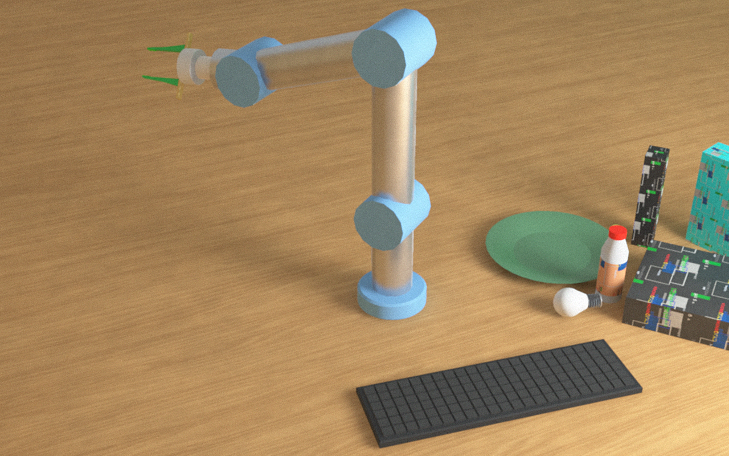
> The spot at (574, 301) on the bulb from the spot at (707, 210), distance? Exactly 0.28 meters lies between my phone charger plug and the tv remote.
0.37 meters
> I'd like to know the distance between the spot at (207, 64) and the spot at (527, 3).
1.66 meters
